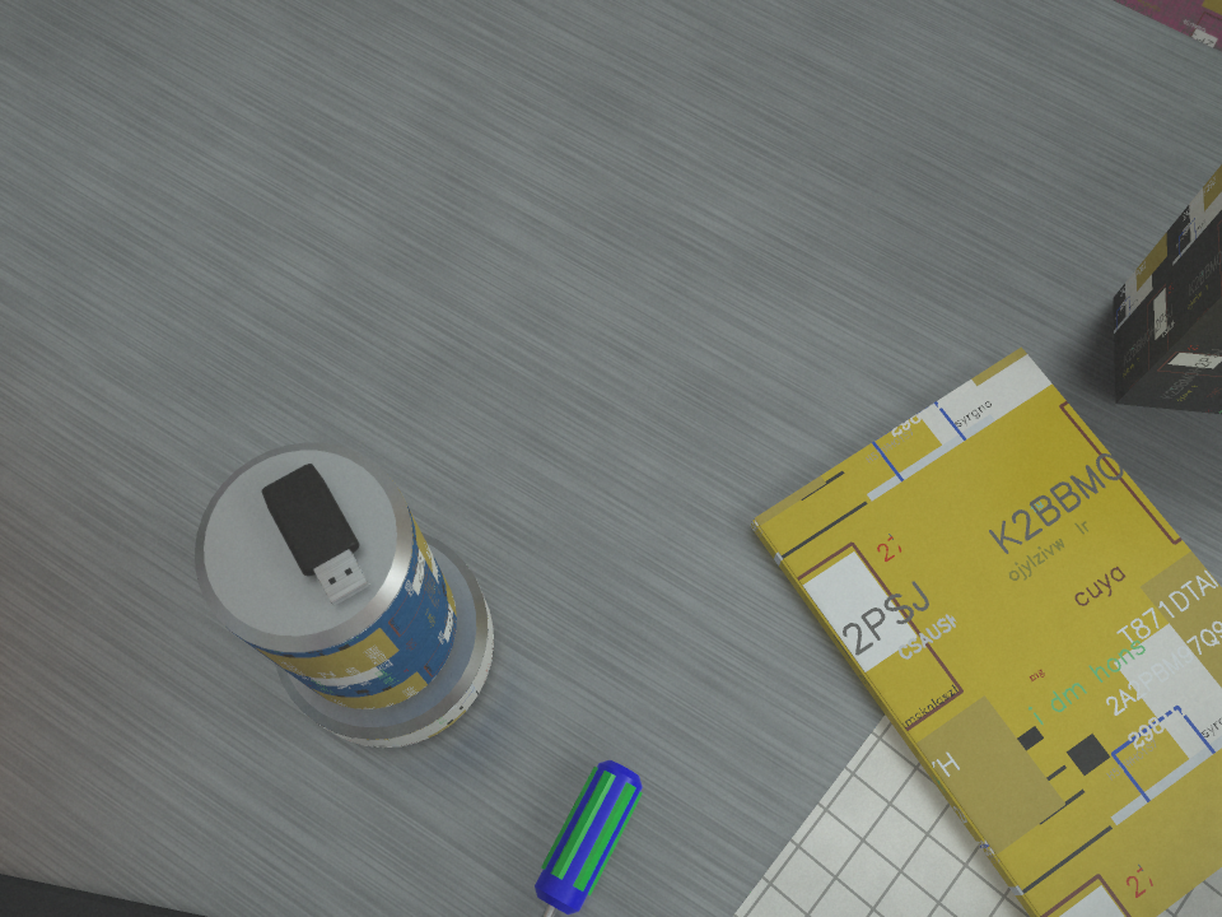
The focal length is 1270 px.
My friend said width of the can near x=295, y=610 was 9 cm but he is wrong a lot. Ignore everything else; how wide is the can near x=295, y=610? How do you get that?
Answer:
Distance ≈ 38.5 cm
Endpoints: (271, 660), (396, 485)
Apparent size = √((396 − 271)² + (660 − 485)²) = 215 px
Real size = distance × apparent size ÷ focal length = 38.5 × 215 ÷ 1270 = 6.5 cm
